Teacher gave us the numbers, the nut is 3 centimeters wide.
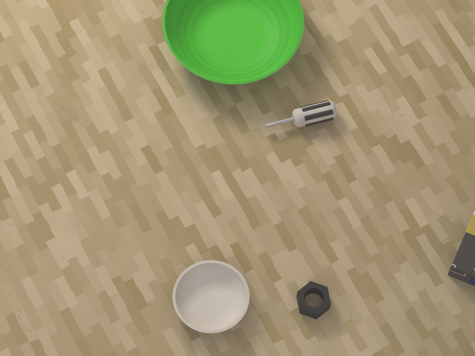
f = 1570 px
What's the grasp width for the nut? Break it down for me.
Real size ≈ 3.0 cm (your figure)
So the width is 3.0 cm.
